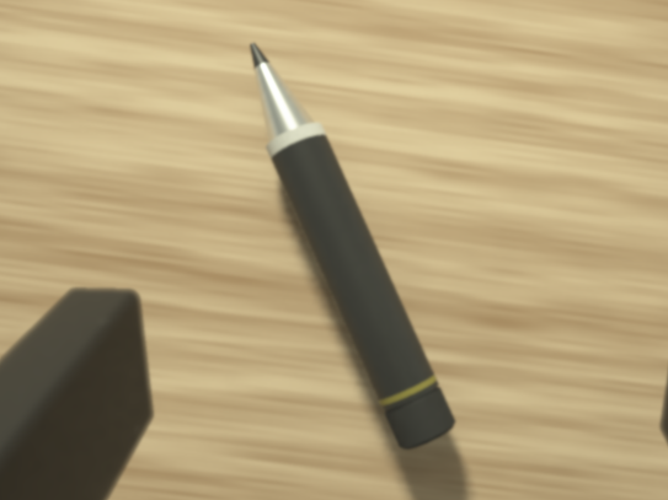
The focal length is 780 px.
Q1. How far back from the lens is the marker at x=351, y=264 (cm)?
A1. 19.6

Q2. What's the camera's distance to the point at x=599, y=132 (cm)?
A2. 21.2

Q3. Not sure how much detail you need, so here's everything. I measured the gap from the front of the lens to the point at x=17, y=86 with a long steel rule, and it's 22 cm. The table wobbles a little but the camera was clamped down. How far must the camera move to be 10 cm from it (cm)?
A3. 12

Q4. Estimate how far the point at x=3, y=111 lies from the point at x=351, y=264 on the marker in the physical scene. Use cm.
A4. 10.5

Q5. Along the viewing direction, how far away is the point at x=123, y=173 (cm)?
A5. 21.7

